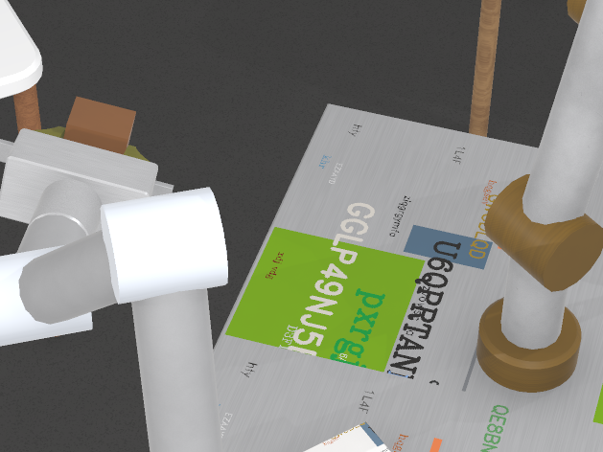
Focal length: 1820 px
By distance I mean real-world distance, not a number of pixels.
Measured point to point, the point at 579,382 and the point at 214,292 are 117.6cm apart.
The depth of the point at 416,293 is 145.7cm.
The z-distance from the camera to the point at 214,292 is 251.8cm.
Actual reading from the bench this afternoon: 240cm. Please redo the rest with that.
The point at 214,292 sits 240cm from the camera.
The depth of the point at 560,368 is 130.3cm.
